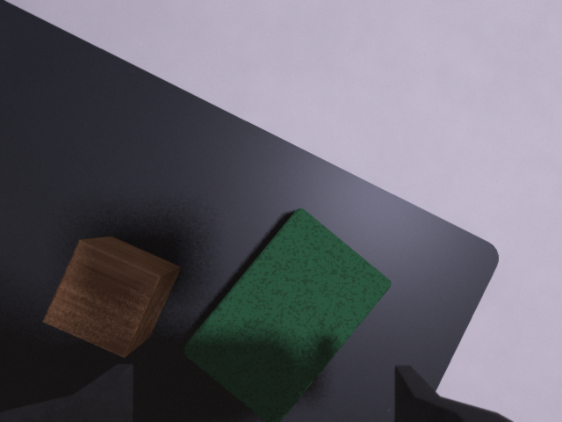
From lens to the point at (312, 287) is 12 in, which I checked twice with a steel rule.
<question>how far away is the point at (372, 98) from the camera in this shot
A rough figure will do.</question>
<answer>About 14 in.</answer>
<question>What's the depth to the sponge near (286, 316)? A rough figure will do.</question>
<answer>About 12 in.</answer>
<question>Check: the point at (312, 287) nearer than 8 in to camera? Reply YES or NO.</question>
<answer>NO.</answer>
